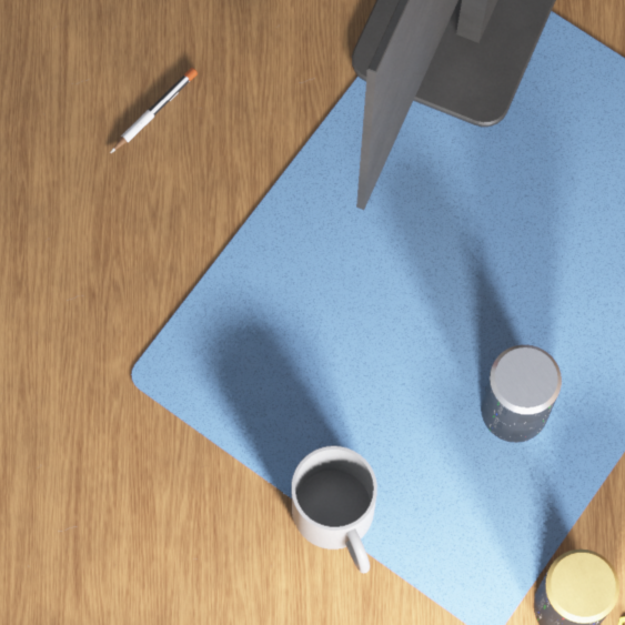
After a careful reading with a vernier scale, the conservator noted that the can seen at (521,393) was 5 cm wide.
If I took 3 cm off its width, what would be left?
It works out to 2 cm.
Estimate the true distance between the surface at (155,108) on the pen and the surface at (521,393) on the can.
Straight line: 39 cm.
